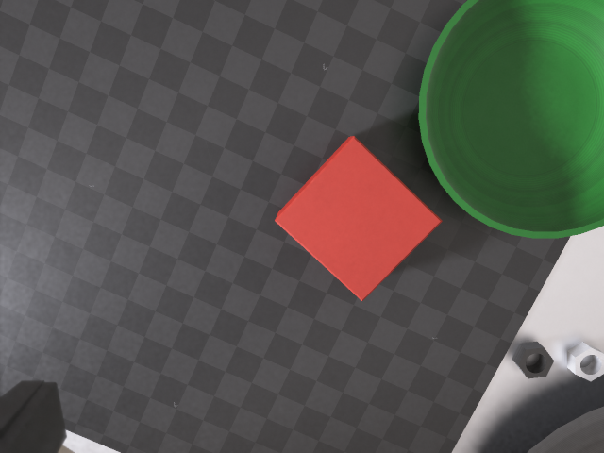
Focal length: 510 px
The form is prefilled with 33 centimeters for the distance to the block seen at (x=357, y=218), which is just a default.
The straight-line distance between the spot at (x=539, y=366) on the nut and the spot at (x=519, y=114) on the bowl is 13 centimeters.
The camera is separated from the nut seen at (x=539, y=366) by 27 centimeters.
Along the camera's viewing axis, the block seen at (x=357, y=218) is 23 centimeters out.
